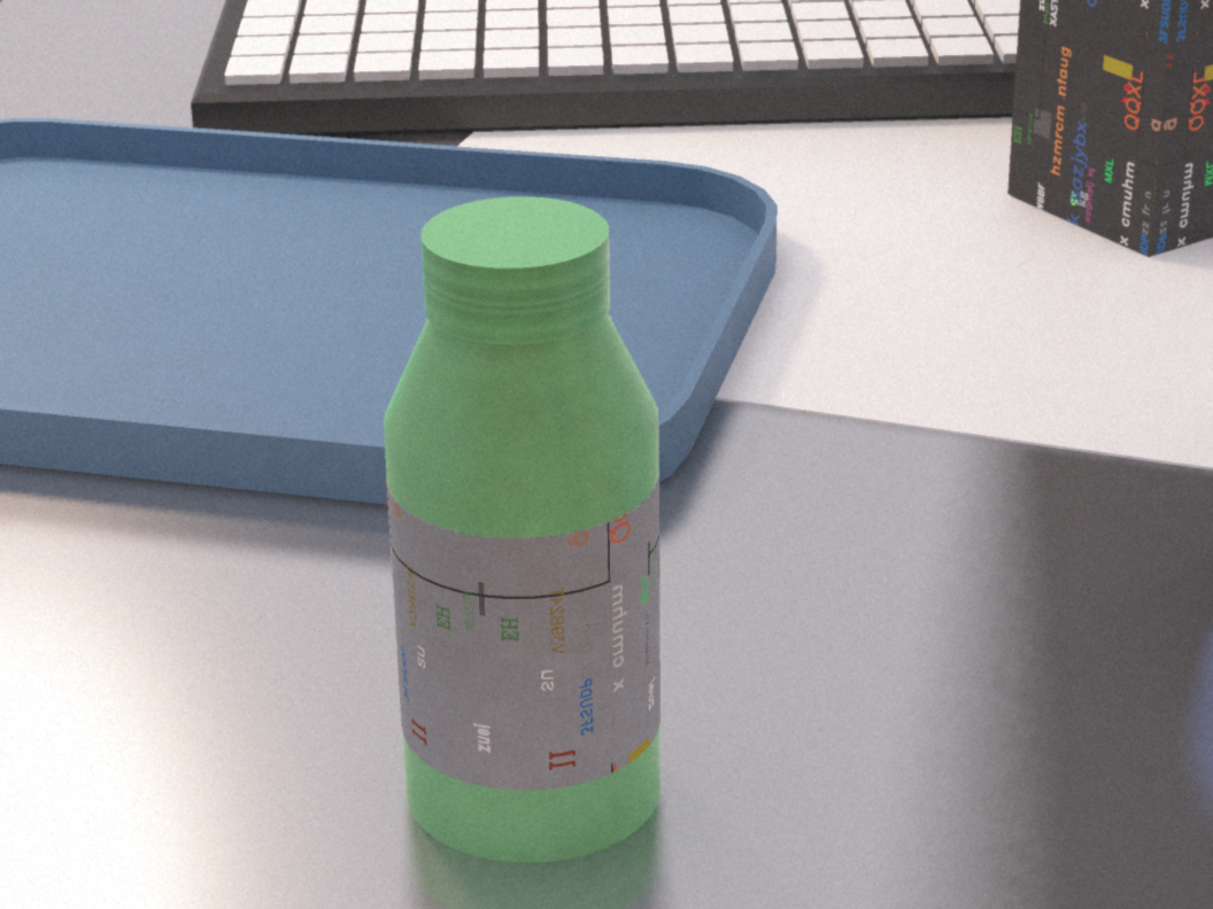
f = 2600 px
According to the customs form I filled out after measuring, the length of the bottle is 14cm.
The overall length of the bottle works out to 14cm.
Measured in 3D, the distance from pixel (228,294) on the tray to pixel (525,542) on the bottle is 32cm.
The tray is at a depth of 81cm.
